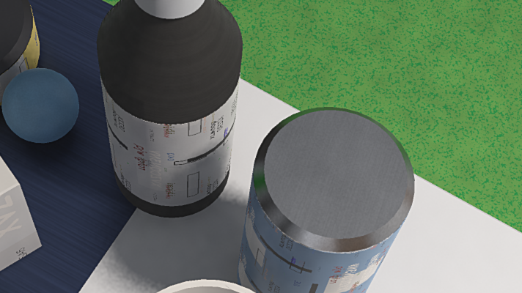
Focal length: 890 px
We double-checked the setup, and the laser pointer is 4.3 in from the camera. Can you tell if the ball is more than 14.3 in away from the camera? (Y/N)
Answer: Y
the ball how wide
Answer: 1.5 in
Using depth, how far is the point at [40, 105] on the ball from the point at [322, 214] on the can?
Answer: 7.2 in
